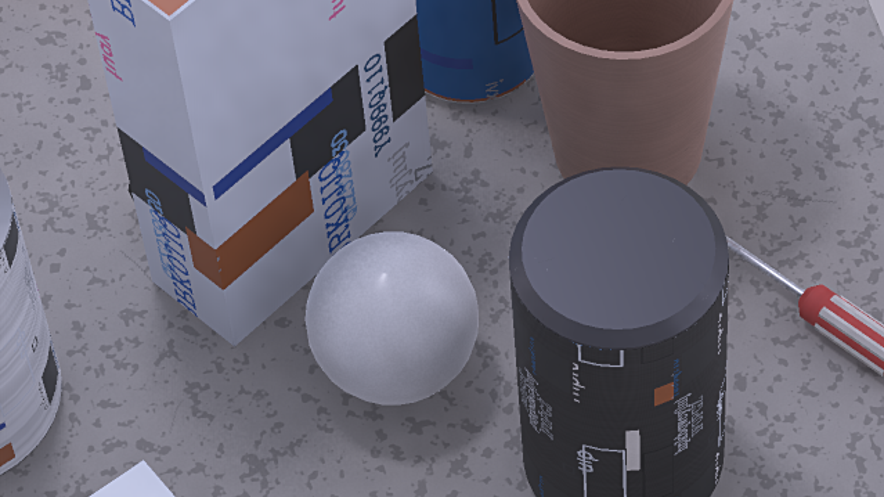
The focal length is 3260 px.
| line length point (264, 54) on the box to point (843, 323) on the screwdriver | 21.8 centimetres |
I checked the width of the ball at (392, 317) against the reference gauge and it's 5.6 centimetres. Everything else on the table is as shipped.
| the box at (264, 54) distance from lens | 101.2 centimetres |
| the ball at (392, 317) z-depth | 104.7 centimetres |
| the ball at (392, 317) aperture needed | 5.6 centimetres |
